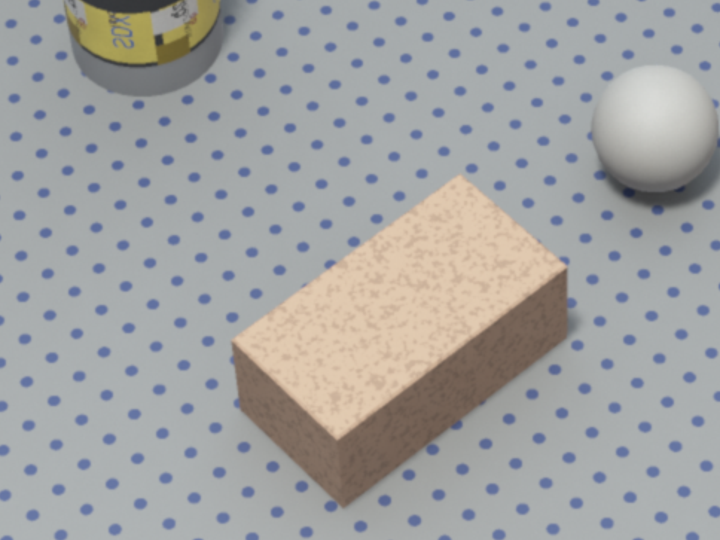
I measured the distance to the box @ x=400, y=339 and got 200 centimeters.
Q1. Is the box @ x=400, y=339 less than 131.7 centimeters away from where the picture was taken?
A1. nope

